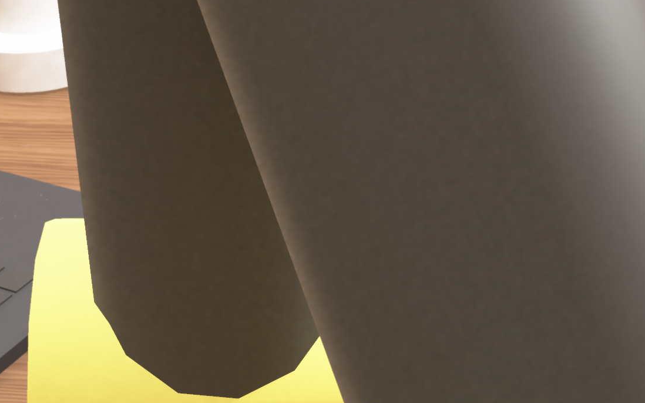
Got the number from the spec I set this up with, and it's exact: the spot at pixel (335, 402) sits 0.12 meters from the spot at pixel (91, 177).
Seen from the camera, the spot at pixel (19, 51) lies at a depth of 1.09 meters.
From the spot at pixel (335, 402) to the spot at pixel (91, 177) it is 0.12 meters.
